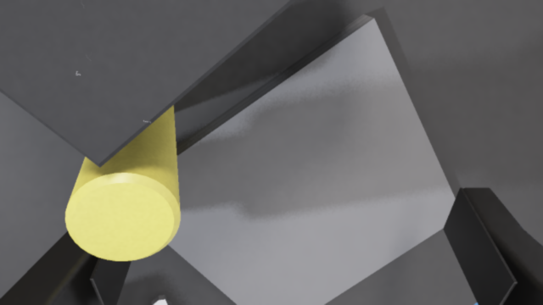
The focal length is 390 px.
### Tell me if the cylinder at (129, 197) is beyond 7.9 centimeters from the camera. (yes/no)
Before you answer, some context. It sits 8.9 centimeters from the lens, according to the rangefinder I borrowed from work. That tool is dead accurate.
yes

